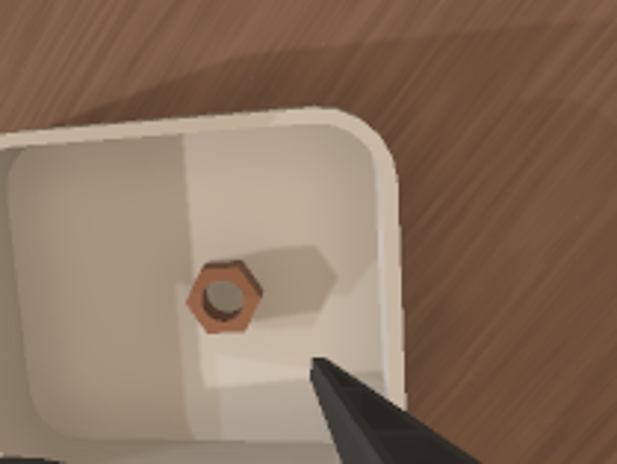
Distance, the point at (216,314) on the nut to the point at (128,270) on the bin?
around 62 mm

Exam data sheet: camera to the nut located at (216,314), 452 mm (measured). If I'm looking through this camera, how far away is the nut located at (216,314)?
452 mm

